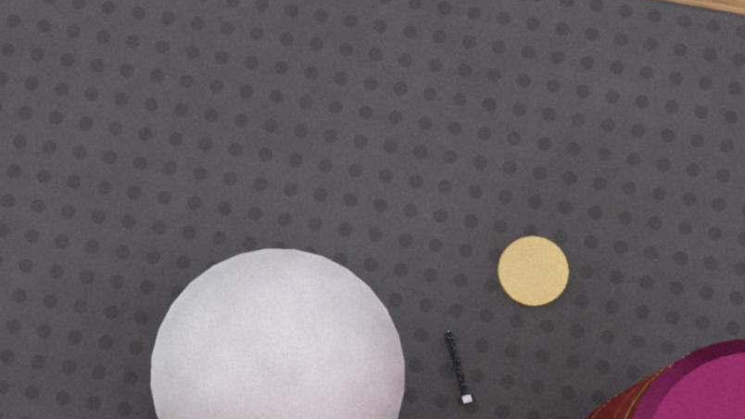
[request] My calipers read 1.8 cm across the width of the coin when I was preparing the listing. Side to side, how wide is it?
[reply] The width of the coin is 1.8 cm.
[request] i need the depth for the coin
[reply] The camera is separated from the coin by 51.3 cm.
